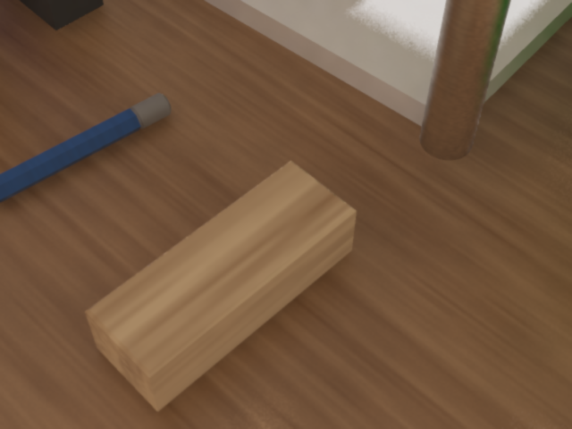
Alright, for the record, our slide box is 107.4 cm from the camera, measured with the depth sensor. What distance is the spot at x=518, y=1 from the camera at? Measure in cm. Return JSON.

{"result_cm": 32.8}

